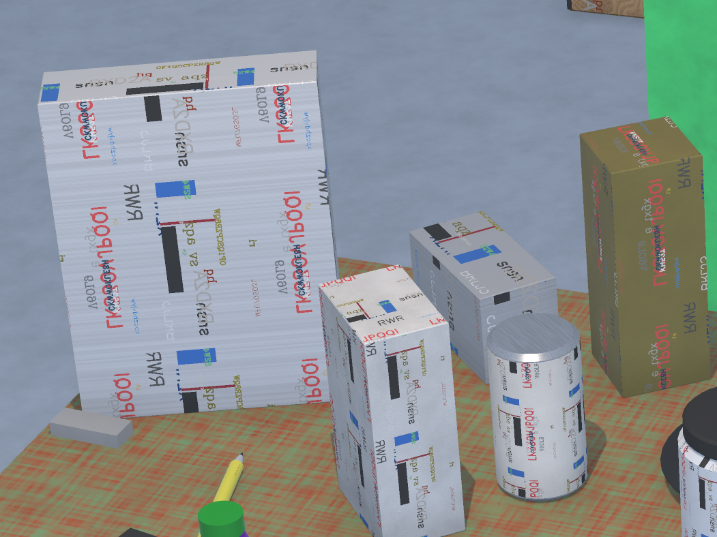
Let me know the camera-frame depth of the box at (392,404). Roughly 2.19 meters.
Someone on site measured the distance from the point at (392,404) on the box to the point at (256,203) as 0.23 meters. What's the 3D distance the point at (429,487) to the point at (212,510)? Roughly 0.2 meters.
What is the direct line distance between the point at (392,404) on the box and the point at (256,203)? 0.23 meters.
